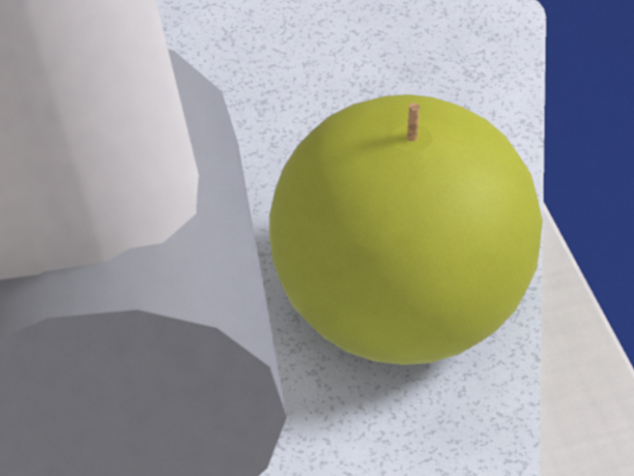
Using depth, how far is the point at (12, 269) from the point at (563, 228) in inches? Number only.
45
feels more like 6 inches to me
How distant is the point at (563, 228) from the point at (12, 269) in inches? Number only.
45
